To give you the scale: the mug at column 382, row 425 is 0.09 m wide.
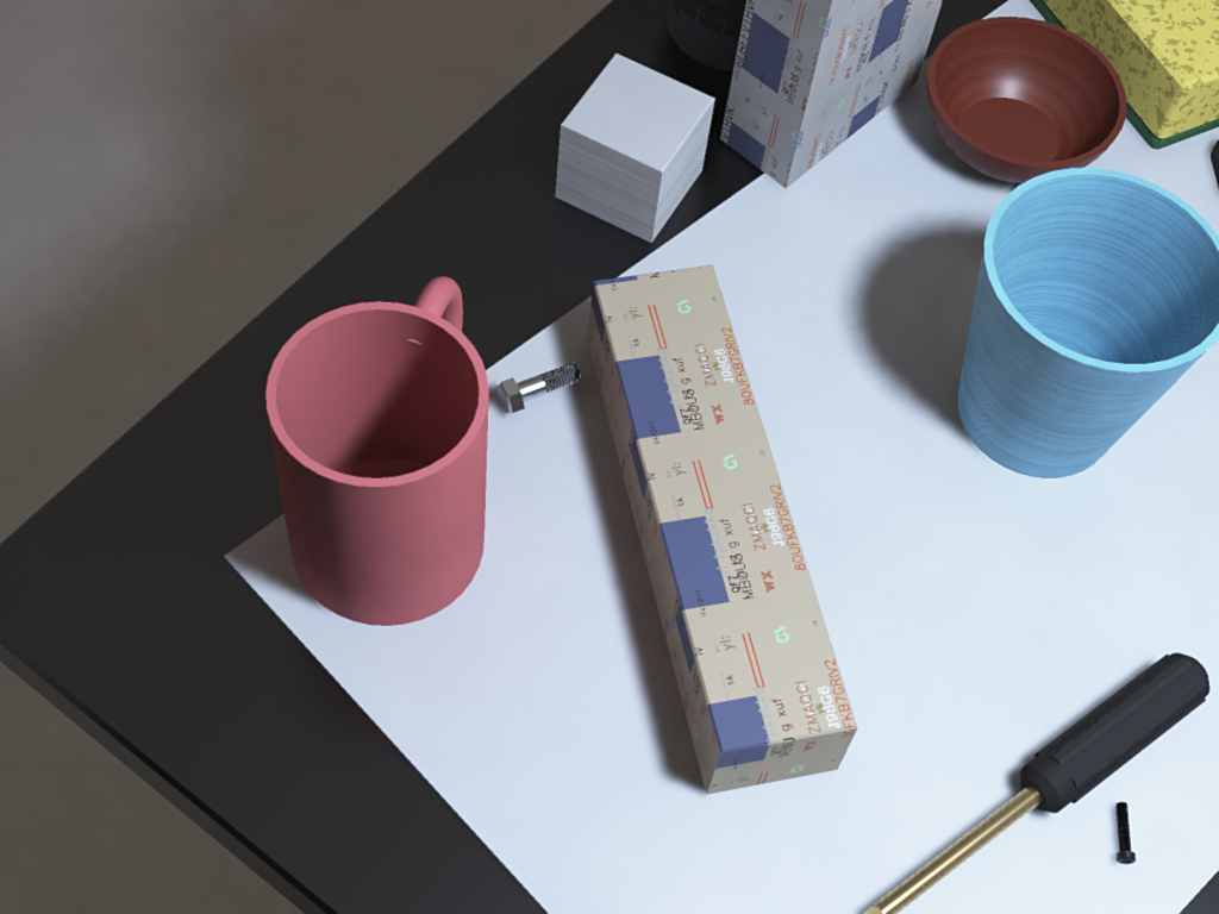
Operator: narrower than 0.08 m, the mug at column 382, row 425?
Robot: No.
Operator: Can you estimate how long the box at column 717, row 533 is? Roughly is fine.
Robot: 0.26 m.
